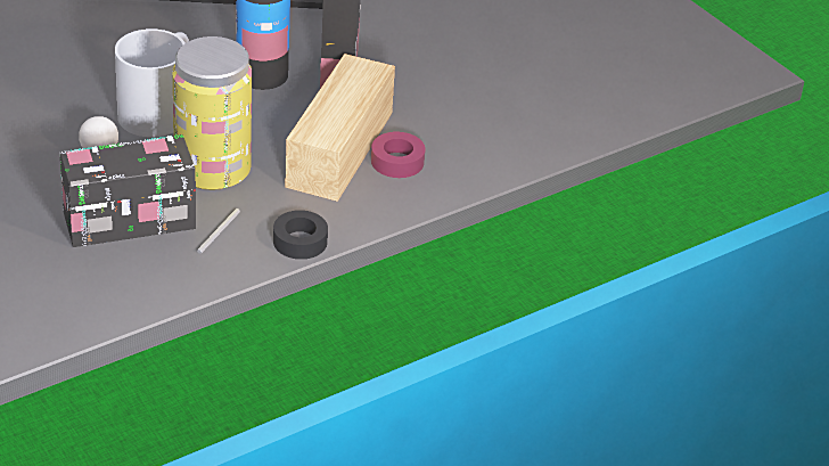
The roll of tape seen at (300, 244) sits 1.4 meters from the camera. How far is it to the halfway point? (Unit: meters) 0.7 meters.
